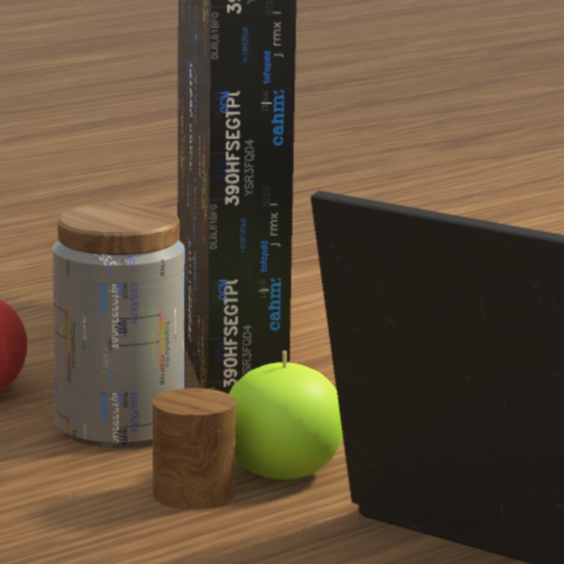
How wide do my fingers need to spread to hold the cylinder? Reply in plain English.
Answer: It measures about 0.05 meters.
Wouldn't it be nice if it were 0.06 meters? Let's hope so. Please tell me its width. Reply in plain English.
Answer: Close to 0.05 meters.
